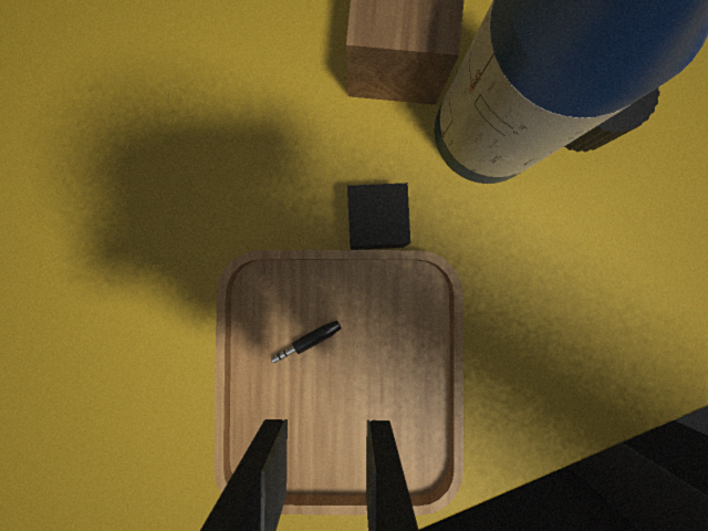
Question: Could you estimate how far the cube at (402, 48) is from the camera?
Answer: 6.5 in

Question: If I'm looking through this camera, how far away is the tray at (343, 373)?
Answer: 8.2 in

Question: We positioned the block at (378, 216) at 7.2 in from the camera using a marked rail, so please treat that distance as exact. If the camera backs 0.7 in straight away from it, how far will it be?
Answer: 7.9 in

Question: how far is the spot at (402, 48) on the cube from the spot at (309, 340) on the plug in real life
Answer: 5.5 in

